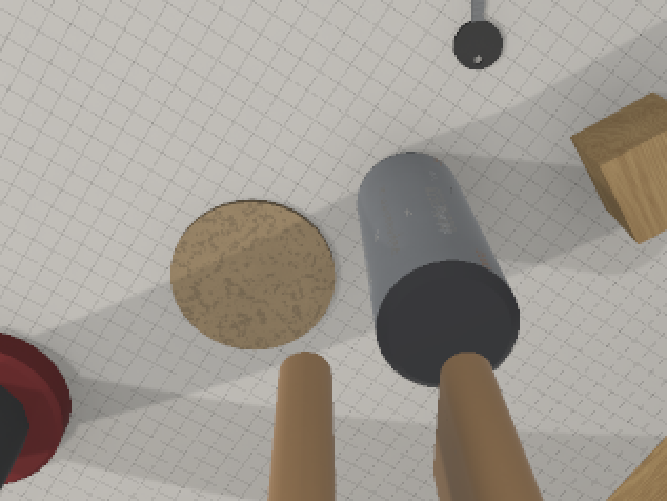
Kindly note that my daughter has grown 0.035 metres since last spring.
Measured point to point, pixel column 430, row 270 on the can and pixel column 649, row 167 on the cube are 0.141 metres apart.
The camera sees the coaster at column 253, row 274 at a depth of 0.425 metres.
